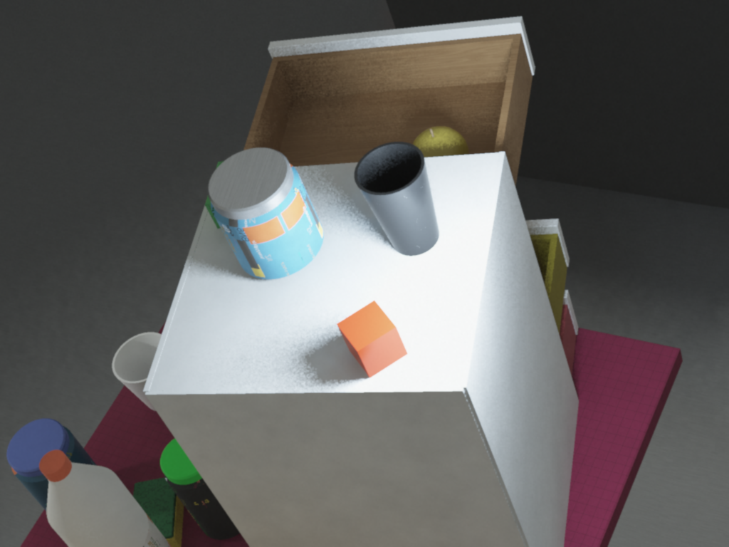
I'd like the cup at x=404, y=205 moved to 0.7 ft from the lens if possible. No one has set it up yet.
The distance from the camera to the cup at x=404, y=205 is 4.2 ft.
